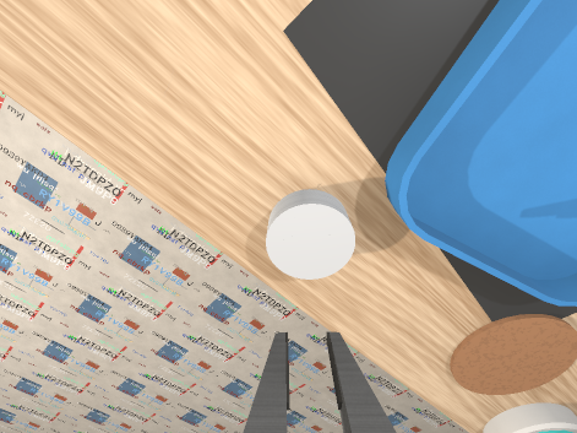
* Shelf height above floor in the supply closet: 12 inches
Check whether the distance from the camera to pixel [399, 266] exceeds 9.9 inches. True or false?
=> false
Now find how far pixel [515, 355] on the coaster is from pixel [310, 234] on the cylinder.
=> 8.8 inches
